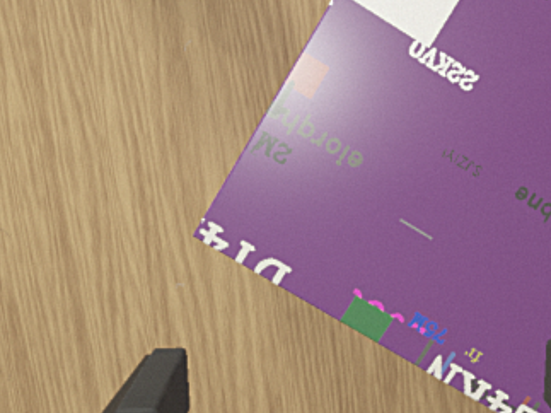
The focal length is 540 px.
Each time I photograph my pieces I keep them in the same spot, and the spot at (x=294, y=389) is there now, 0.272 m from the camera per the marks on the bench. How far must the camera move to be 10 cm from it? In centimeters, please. 17.2 cm.
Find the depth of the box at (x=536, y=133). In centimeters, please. 18.4 cm.
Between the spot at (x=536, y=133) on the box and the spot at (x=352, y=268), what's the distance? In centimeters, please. 8.2 cm.
